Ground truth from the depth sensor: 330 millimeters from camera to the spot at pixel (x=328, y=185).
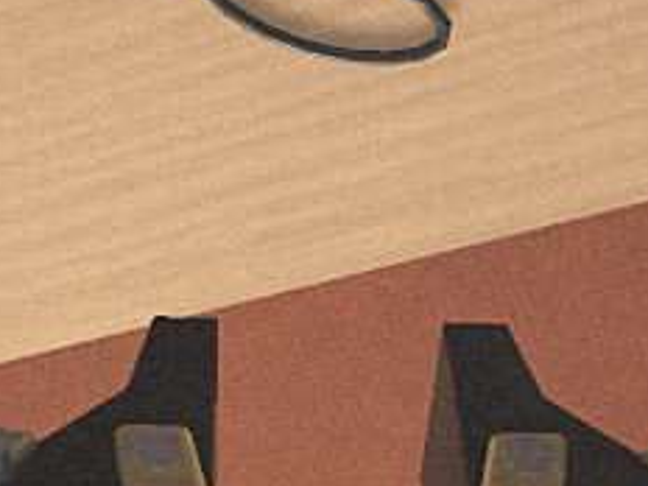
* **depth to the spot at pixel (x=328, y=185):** 330 millimeters
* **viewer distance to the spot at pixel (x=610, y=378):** 1308 millimeters
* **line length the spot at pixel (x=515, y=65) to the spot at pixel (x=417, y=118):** 26 millimeters
